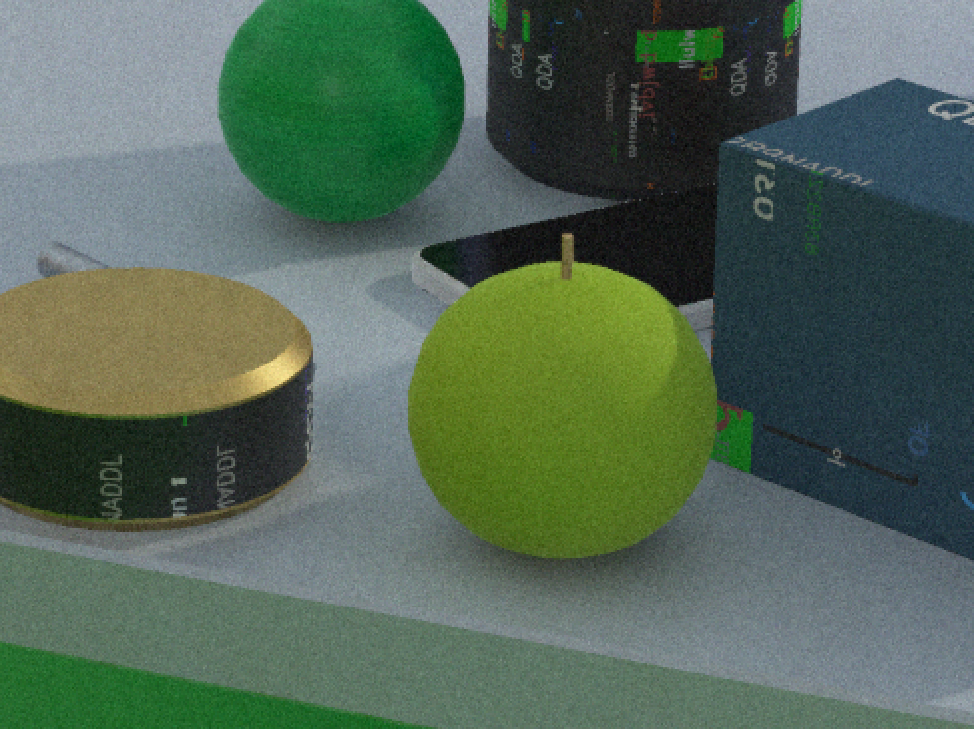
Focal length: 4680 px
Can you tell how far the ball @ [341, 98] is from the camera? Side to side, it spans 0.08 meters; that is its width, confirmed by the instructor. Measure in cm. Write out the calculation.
Actual span ~ 8.0 cm (from the question)
Opposite edges: (254, 184), (429, 10)
Span in pixels = sqrt((429 - 254)**2 + (184 - 10)**2) = 247 px
Depth = focal length * actual span / span in pixels = 4680 * 8.0 / 247 = 151.6 cm
